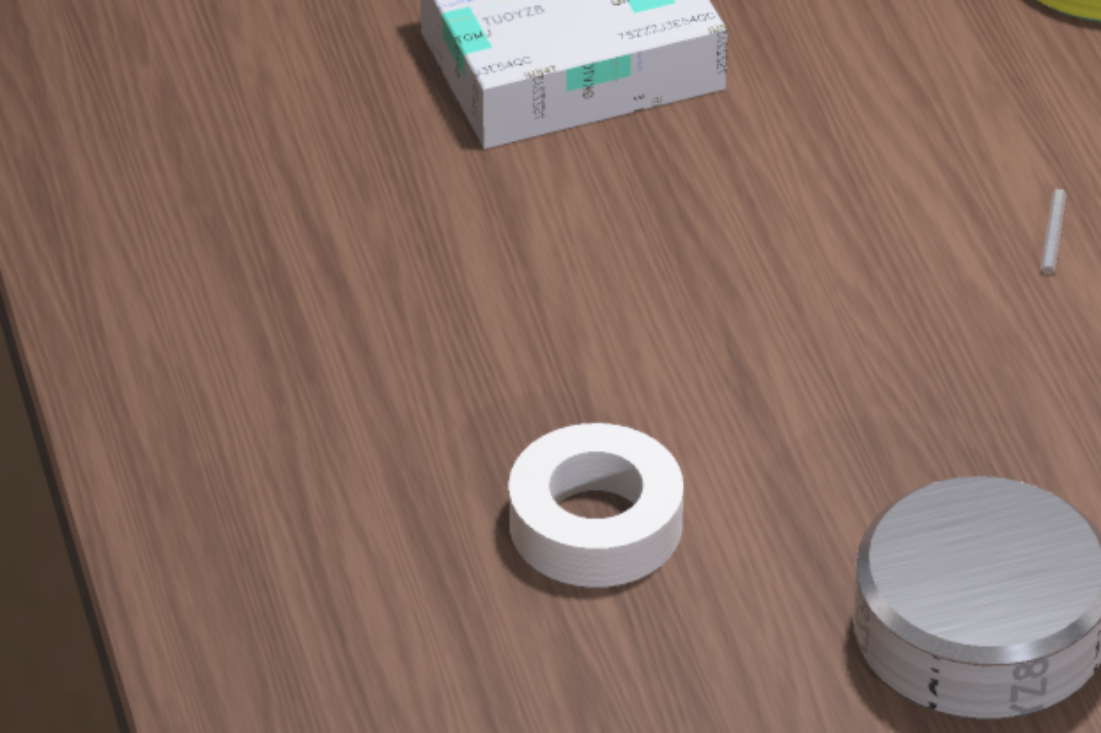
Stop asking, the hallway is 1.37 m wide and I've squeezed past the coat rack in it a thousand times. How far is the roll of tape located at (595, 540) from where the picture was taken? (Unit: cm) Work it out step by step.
Real size: about 5.8 cm
Opposite edges: (510, 505), (682, 505)
Apparent size = 682 - 510 = 172 px
Focal length: about 4930 px
Distance = focal length * real size / apparent size = 4930 * 5.8 / 172 = 166.2 cm
